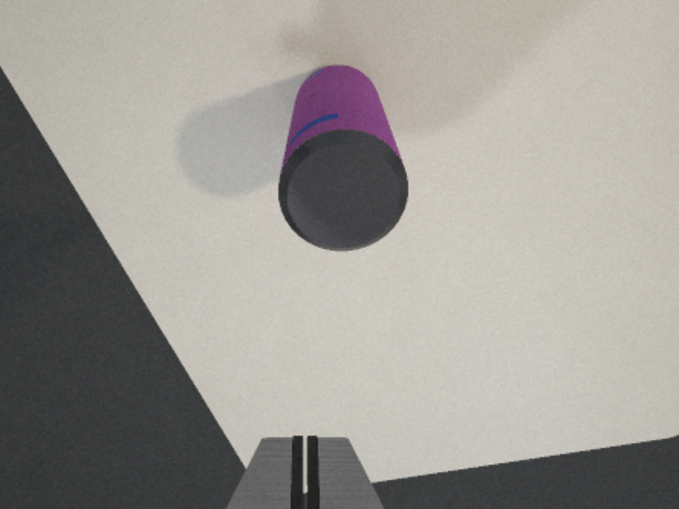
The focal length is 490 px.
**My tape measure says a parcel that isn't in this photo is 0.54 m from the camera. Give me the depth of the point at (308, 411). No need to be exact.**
0.46 m.

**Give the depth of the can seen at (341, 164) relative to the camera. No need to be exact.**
0.19 m.

